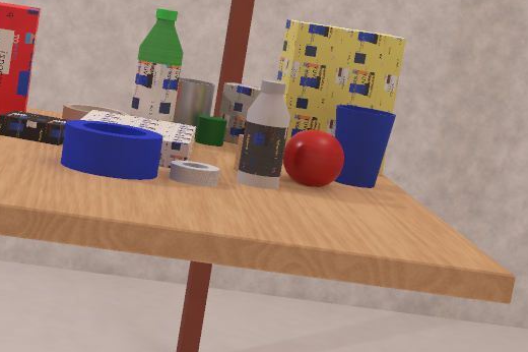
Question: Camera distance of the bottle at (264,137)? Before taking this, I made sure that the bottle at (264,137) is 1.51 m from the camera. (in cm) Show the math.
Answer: Distance from the camera = 151.0 cm (your figure)
Answer: 151.0 cm
